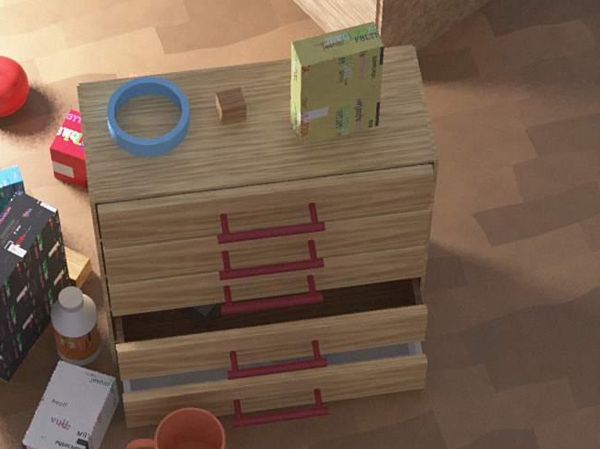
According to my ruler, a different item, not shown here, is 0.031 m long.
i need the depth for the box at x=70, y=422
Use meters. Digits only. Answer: 2.64
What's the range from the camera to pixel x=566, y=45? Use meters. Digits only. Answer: 3.01
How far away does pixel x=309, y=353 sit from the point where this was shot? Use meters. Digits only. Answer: 2.66
